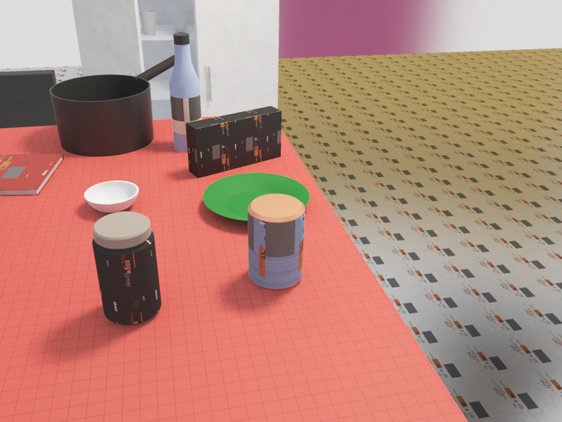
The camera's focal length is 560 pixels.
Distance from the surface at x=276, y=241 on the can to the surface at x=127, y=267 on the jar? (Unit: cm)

18 centimetres

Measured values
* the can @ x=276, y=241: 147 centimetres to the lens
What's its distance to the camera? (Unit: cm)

147 centimetres

